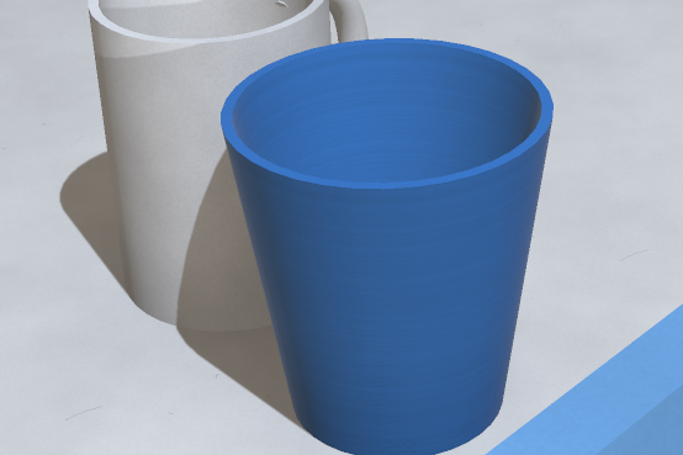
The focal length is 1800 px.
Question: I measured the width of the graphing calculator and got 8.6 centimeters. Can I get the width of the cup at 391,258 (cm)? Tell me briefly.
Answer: Approximately 7.5 centimeters.

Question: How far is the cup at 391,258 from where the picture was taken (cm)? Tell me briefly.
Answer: 44.4 centimeters from the camera.

